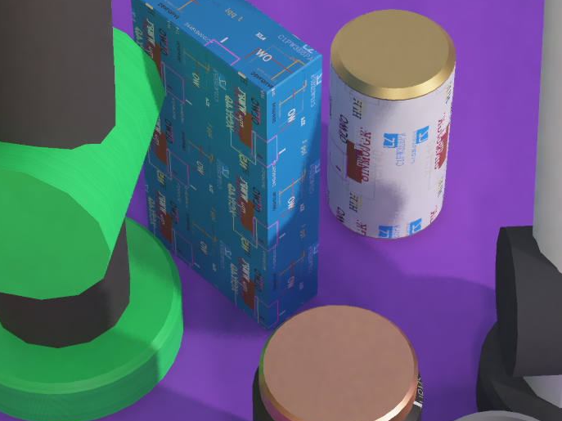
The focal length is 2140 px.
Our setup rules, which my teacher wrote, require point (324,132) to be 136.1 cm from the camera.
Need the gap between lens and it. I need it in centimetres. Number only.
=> 124.9
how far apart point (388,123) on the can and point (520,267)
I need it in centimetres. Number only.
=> 13.5
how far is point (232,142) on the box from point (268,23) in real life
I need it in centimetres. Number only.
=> 6.4
